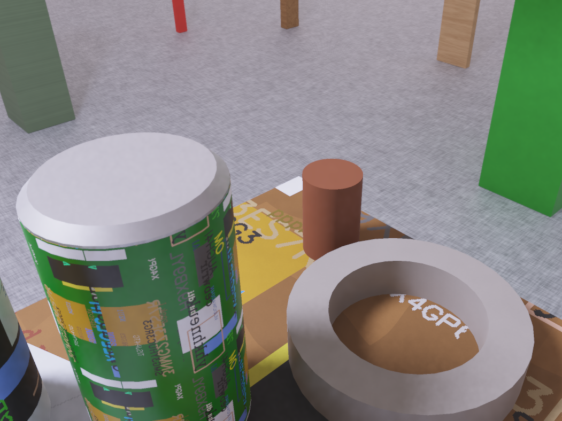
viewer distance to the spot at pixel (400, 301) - 12 inches
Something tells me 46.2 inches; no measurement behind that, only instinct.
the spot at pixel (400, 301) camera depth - 12 inches
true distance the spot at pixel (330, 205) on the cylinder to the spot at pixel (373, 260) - 1.5 inches
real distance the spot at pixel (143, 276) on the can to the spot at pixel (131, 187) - 1.1 inches
